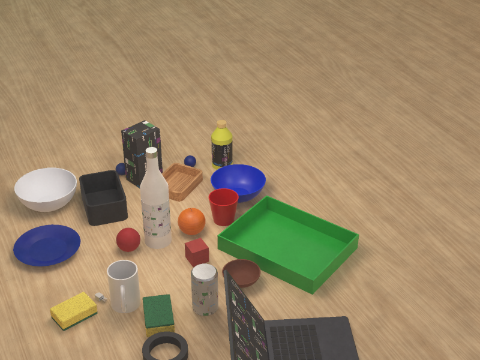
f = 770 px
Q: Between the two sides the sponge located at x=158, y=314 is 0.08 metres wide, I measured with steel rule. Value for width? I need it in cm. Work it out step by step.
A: True span = 8.0 cm (given)
Answer: 8.0 cm
